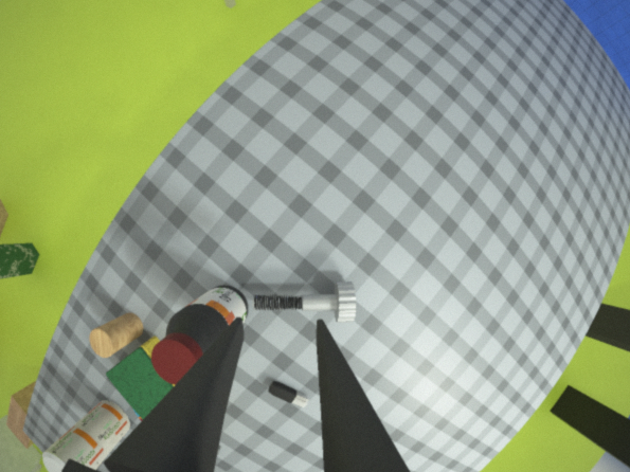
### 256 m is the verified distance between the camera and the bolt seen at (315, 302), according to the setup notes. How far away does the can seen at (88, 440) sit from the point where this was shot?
185 mm

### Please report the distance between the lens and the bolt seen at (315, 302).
It looks closer to 256 mm, so I'd double-check that 256 m.

